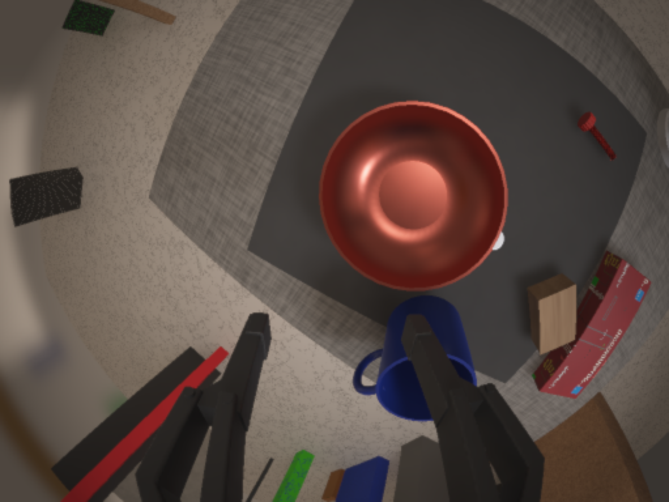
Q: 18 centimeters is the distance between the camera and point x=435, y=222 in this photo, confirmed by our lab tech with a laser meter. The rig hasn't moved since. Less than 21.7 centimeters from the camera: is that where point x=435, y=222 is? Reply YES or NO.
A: YES
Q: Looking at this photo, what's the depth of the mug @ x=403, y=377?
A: 19 centimeters
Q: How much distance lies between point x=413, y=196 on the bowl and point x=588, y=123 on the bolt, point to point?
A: 15.9 centimeters
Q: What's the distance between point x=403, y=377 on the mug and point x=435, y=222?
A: 12.4 centimeters
